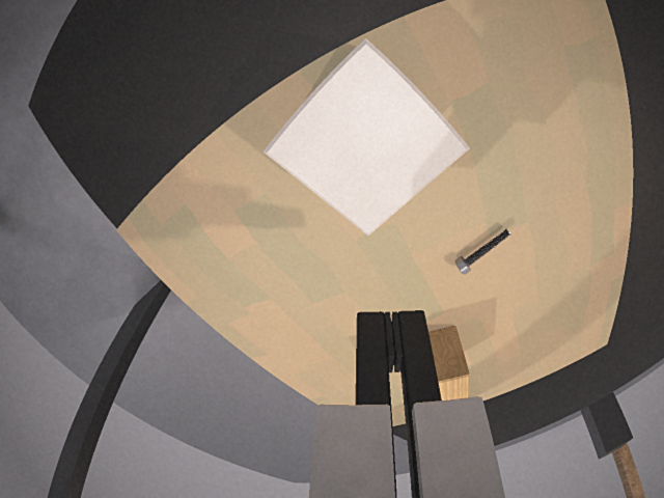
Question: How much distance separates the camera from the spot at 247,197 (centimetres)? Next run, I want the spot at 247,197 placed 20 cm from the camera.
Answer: About 16.2 cm

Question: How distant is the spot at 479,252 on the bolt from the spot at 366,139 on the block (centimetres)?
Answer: About 11.5 cm

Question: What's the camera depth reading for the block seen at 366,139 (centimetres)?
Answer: About 9 cm

